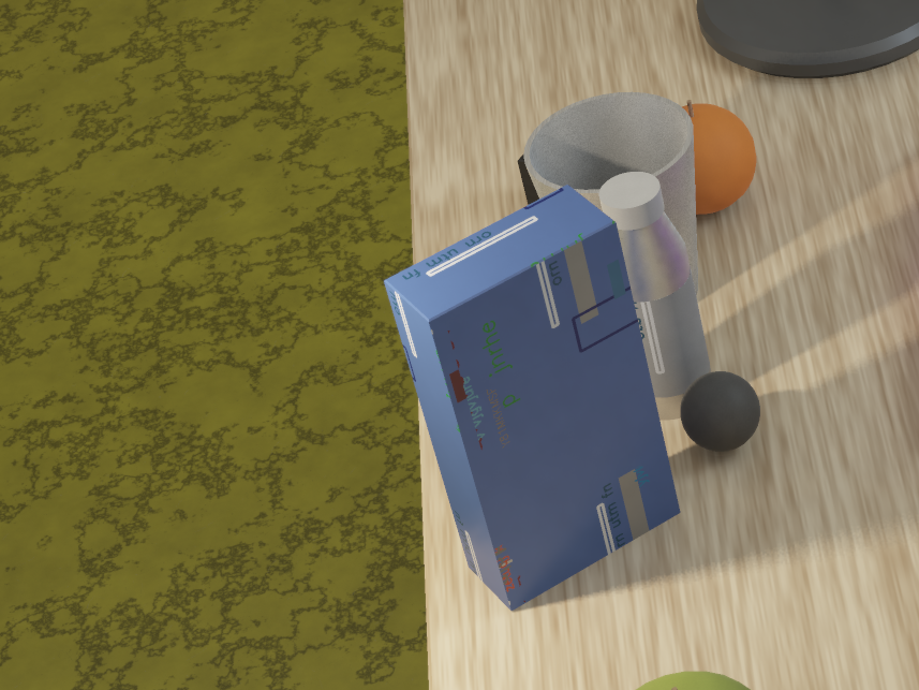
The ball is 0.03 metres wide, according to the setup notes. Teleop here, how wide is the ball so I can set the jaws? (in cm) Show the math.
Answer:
Physical size = 3.0 cm, as given
There's nothing to calculate: the width is 3.0 cm.
